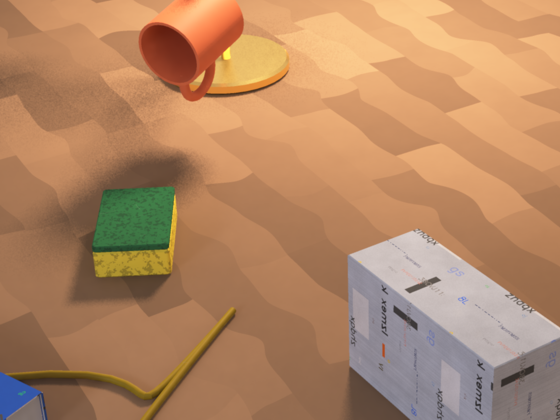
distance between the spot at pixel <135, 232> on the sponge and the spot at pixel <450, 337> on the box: 14.1 inches.
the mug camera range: 47.3 inches.
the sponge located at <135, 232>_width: 2.8 inches.
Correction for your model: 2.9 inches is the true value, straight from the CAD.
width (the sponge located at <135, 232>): 2.9 inches.
